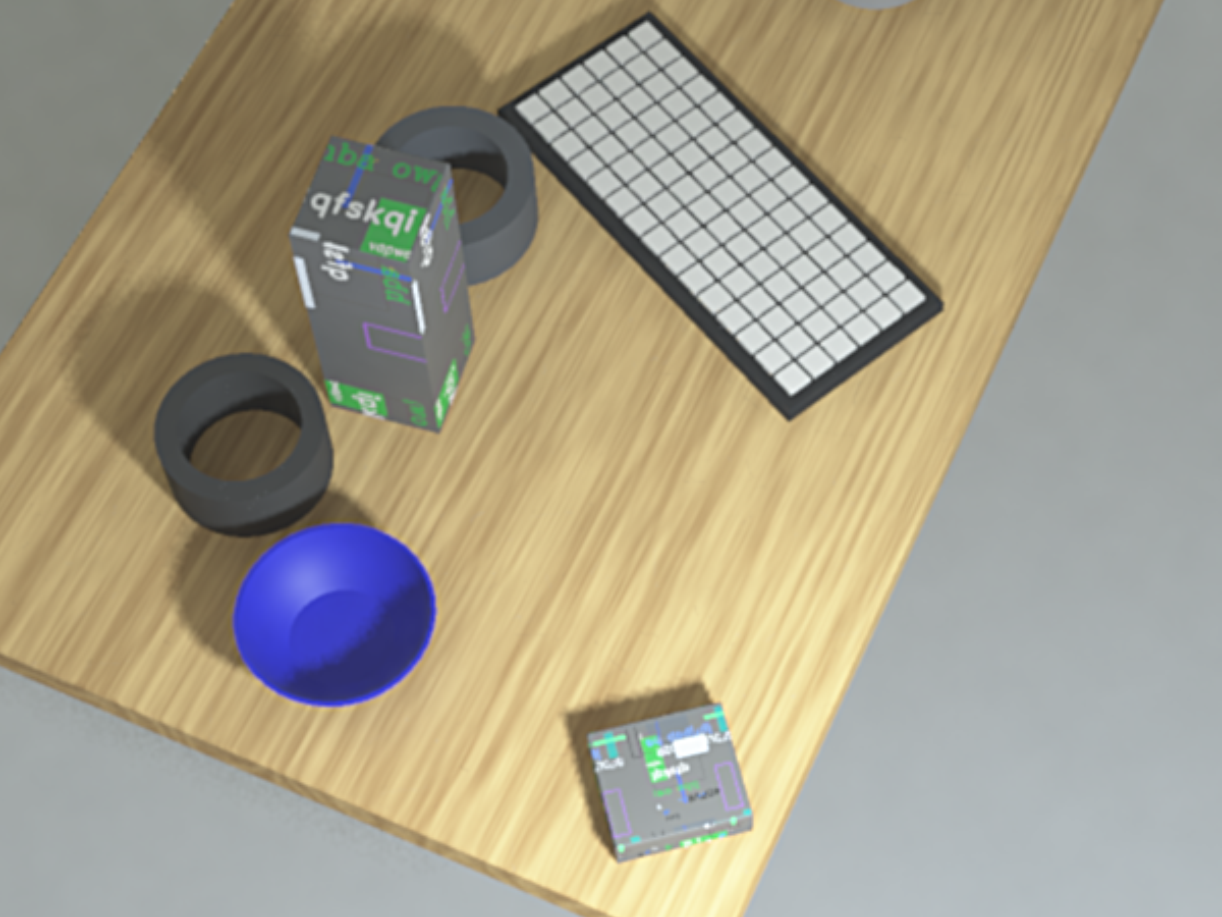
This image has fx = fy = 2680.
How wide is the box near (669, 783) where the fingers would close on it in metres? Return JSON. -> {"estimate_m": 0.08}
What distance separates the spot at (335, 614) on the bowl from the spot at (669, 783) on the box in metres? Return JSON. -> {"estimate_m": 0.24}
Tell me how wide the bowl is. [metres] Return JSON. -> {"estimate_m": 0.12}
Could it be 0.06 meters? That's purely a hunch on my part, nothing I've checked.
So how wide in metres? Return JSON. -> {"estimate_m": 0.12}
